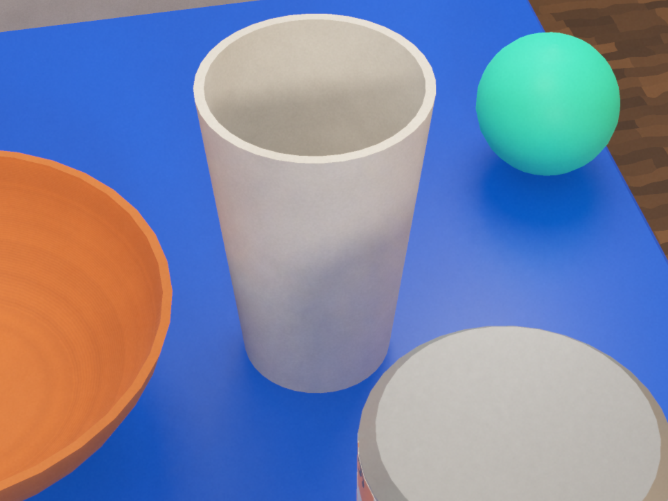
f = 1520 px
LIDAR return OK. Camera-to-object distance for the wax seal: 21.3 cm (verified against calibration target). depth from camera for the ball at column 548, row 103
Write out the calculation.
Physical size: about 5.3 cm
Endpoints: (497, 154), (598, 52)
Size in the image = sqrt((598 - 497)^2 + (154 - 52)^2) = 144 px
Depth = focal length * physical size / size in the image = 1520 * 5.3 / 144 = 55.9 cm
